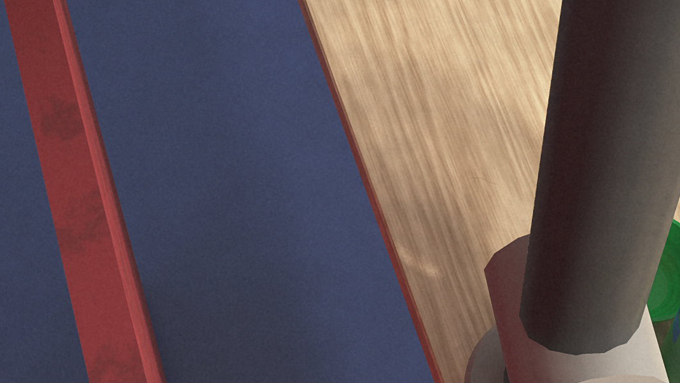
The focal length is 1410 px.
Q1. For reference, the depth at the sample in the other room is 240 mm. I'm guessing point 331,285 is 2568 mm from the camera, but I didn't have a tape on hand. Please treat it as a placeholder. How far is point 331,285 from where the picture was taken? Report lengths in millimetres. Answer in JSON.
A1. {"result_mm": 1907}

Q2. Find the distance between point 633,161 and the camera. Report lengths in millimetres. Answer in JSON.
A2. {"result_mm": 675}

